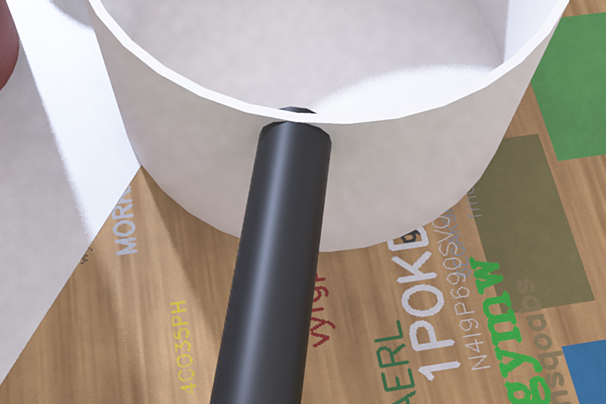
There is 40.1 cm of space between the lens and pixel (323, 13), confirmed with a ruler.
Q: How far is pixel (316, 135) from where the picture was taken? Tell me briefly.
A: The camera is 26.7 cm from pixel (316, 135).
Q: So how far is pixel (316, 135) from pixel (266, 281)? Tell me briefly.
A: 5.4 cm
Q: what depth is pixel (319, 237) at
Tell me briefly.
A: The camera is 25.3 cm from pixel (319, 237).
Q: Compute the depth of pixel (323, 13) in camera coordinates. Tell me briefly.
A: From what you told me, 40.1 cm.
